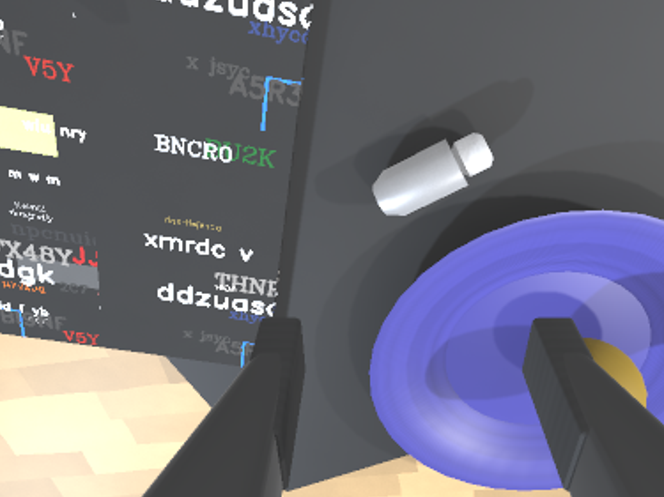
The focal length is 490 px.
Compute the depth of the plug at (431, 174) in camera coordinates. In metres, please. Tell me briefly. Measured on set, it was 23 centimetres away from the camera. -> 0.23 metres.
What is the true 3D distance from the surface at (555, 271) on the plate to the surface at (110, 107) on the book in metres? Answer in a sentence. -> It comes to 0.247 metres.
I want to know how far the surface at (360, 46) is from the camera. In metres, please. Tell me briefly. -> 0.225 metres from the camera.
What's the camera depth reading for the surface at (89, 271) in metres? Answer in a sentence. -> The camera is 0.287 metres from the surface at (89, 271).
